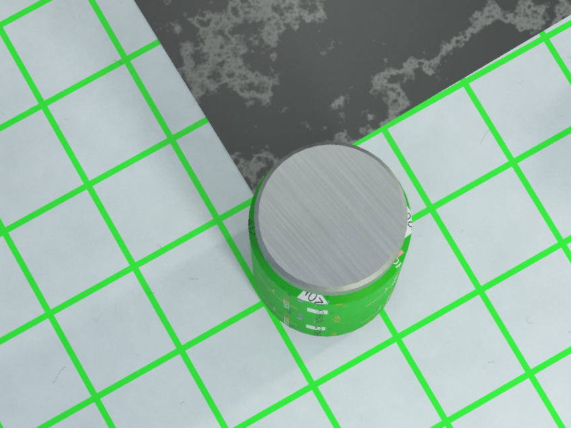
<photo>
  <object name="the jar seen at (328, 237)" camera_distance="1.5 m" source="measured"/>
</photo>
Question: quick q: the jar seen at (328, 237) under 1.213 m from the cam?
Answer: No.

